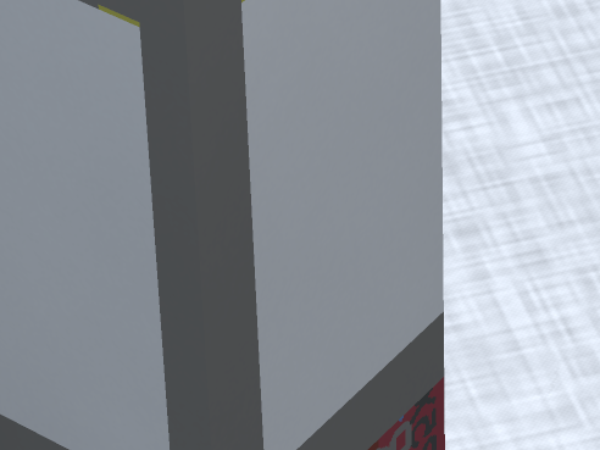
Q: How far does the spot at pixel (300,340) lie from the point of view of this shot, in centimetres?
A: 44.3 centimetres.
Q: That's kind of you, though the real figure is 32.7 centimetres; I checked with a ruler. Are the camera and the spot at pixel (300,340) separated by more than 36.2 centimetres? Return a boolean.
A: False
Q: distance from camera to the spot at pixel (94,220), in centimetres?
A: 31.4 centimetres.
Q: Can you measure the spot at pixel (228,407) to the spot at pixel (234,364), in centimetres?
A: 0.4 centimetres.
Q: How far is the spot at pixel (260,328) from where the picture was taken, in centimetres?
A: 32 centimetres.
